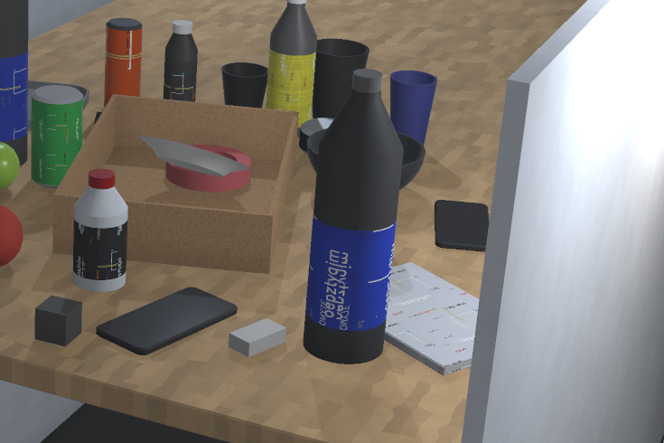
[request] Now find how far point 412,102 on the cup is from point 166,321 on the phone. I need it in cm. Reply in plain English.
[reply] Approximately 66 centimeters.
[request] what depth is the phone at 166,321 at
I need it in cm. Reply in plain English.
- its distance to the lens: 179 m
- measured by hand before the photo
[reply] That 179 m doesn't fit this picture. I'd estimate 179 centimeters.
